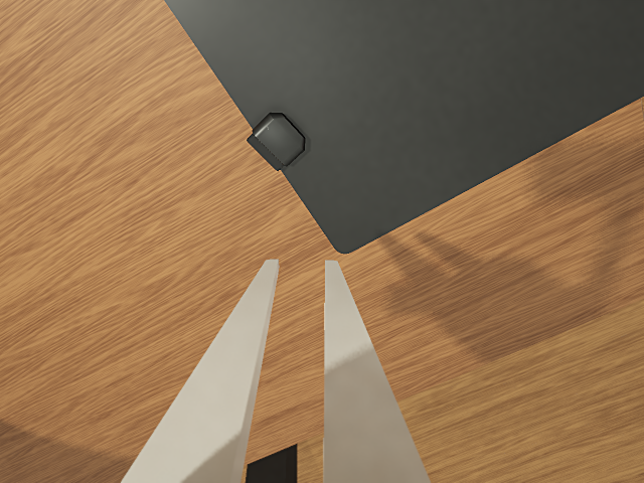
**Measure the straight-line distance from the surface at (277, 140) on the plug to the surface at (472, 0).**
15.5 cm

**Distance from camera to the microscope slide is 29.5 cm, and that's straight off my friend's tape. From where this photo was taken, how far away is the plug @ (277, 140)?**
27.5 cm

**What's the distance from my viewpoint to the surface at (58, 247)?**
32 cm

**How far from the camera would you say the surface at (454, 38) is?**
26 cm

